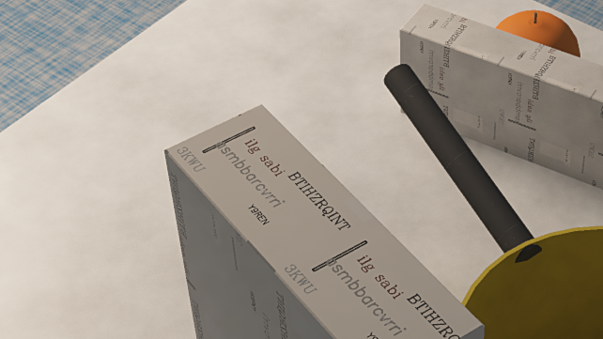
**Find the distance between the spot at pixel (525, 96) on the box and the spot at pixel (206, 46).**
30.9 cm

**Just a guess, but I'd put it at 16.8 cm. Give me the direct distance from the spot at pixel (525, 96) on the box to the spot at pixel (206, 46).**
30.9 cm

